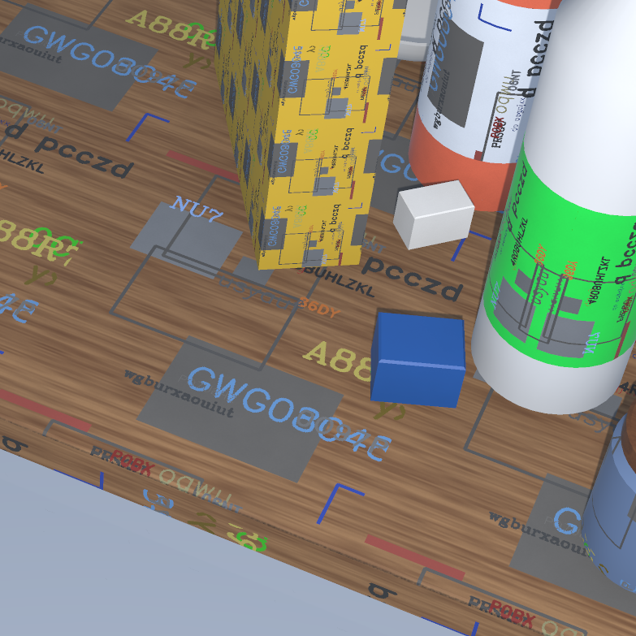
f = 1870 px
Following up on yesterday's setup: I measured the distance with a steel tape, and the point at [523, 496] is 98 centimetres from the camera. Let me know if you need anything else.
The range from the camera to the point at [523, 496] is 98 centimetres.
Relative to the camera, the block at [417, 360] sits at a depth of 98.9 centimetres.
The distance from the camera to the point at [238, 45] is 108.8 centimetres.
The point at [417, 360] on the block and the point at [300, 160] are 12.5 centimetres apart.
